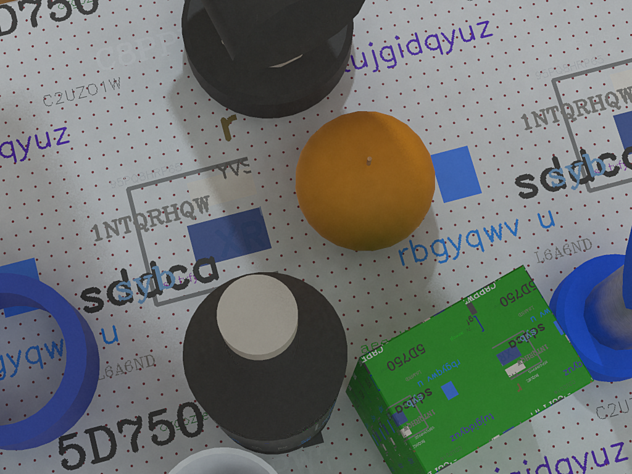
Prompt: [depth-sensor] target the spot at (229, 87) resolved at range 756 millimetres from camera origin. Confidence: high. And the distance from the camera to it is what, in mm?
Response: 756 millimetres

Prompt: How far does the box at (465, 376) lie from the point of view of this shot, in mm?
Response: 580 millimetres

